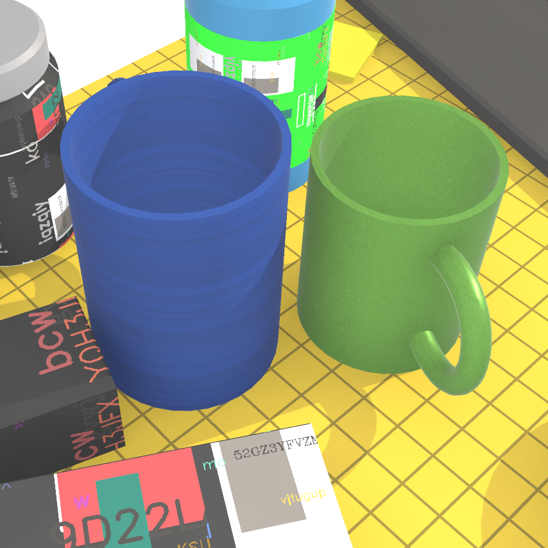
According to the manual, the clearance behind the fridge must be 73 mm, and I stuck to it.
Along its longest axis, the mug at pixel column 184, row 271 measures 125 mm.
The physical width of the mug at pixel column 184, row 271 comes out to 71 mm.
